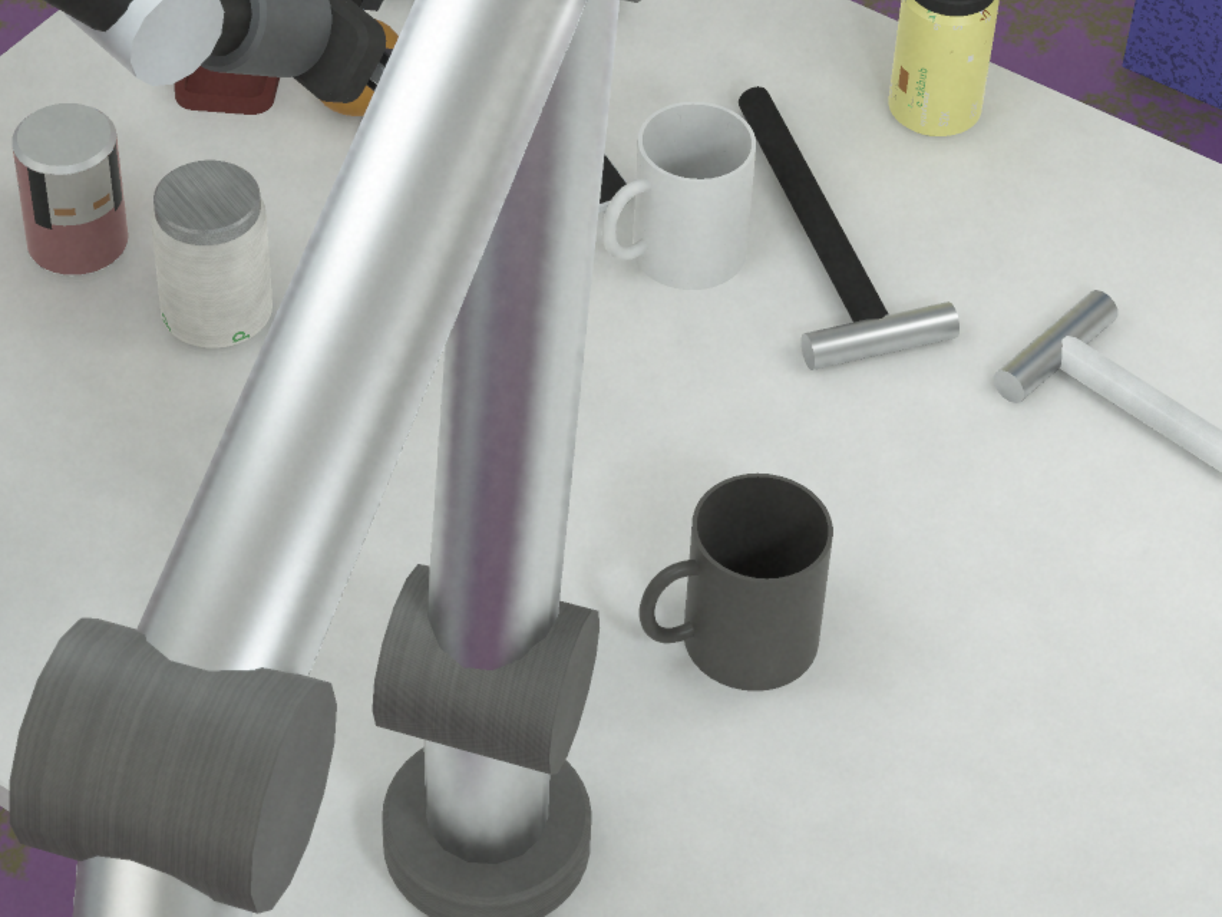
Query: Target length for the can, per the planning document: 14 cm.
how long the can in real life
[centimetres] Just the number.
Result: 13
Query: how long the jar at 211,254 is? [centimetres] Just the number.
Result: 13
